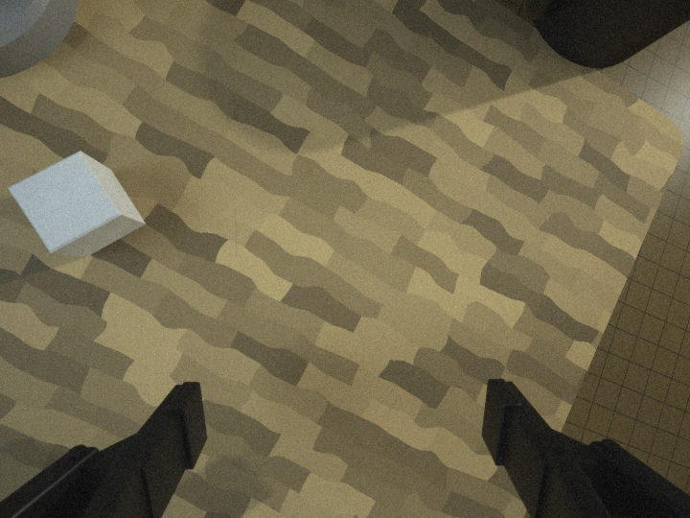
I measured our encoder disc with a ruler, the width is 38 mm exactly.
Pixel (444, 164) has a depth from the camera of 207 mm.
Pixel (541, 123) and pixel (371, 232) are 117 mm apart.
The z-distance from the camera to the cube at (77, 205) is 150 mm.
